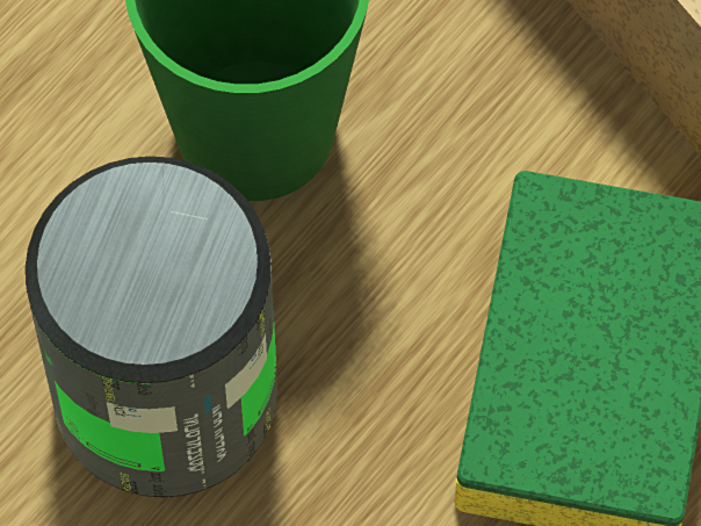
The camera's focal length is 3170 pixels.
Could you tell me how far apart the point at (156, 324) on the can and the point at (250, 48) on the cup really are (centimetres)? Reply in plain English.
Close to 17.5 cm.
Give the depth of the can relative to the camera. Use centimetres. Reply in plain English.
94.1 cm.
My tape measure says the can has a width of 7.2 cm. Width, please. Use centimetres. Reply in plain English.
7.2 cm wide.
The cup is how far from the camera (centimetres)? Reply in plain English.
108 cm.
